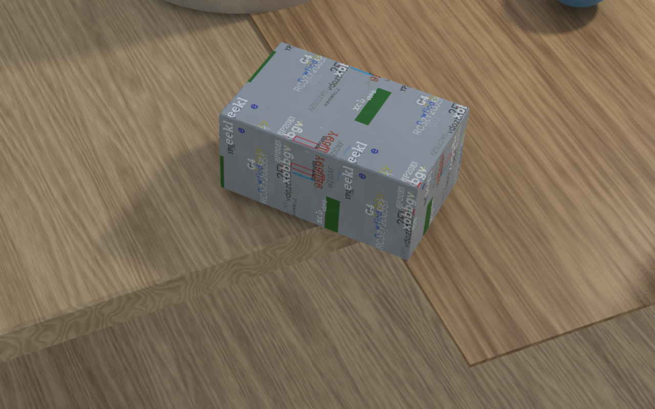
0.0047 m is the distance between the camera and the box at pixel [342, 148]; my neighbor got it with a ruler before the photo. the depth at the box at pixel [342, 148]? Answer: About 0.694 m, going by the photo. Is 0.0047 m a typo?
